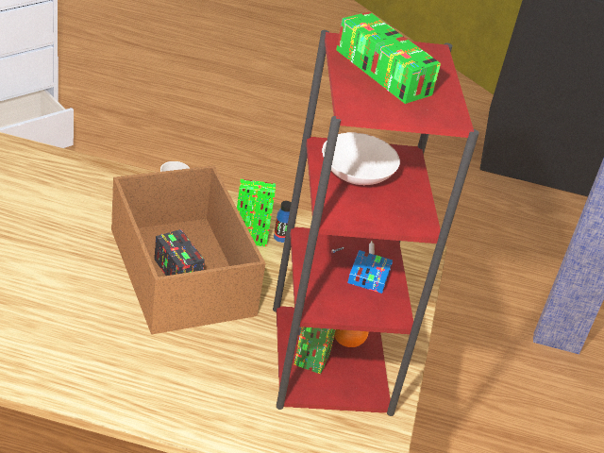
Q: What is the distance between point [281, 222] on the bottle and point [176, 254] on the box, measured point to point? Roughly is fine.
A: 0.3 m.
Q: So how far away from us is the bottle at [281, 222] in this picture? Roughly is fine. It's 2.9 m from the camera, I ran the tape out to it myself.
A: 2.9 m.
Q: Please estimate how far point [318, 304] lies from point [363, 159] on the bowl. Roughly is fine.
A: 0.3 m.
